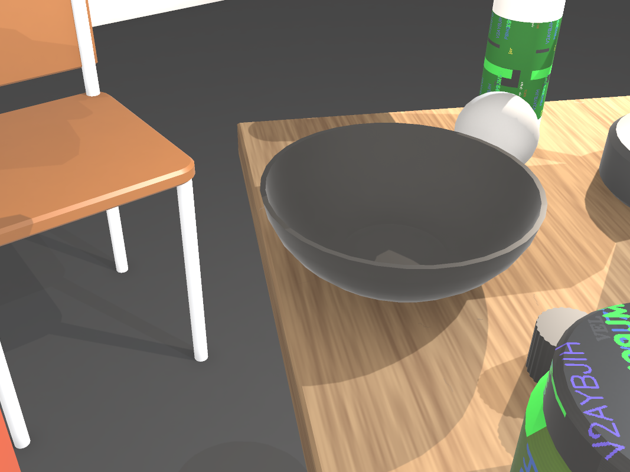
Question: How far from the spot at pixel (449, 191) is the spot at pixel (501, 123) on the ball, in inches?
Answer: 2.4

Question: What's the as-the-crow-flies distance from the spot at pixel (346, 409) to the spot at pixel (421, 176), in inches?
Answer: 7.2

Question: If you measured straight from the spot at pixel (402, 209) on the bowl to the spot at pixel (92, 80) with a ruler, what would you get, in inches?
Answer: 46.9

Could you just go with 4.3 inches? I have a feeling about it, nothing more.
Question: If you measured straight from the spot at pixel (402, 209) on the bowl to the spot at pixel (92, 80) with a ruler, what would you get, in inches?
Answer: 46.9

